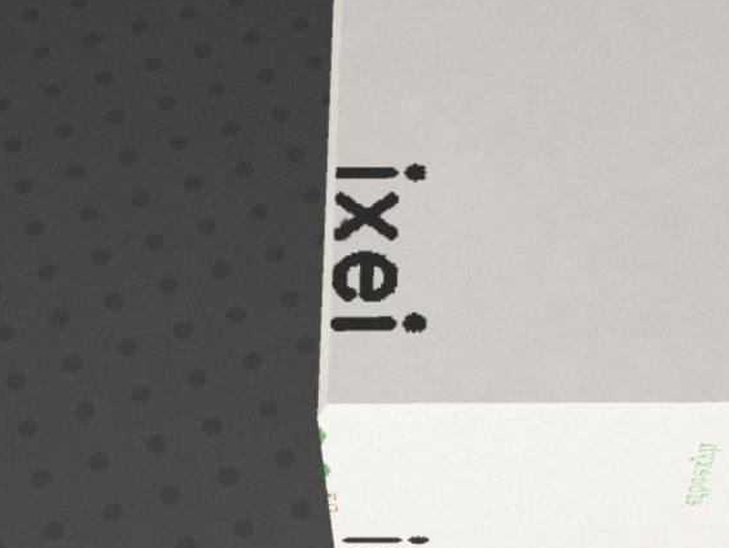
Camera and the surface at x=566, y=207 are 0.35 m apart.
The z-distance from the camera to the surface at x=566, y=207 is 0.35 m.
